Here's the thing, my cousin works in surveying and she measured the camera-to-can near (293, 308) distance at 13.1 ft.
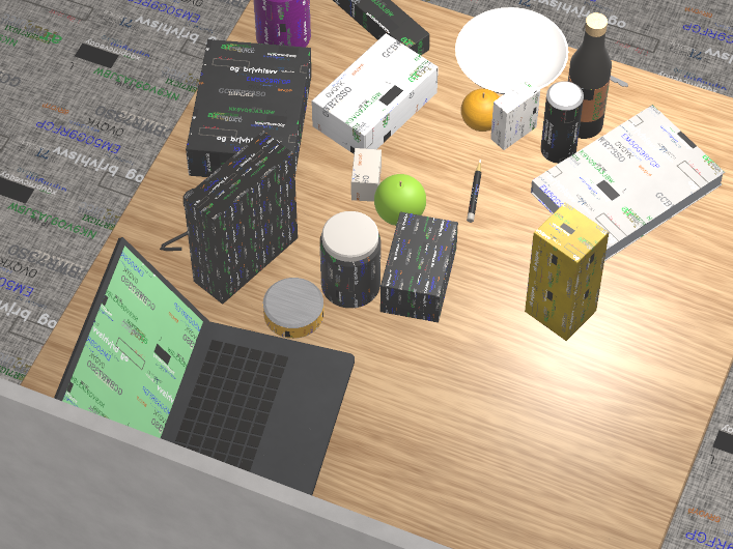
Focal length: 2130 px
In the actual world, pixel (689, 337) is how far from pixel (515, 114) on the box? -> 1.8 ft
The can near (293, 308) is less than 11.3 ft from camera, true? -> nope
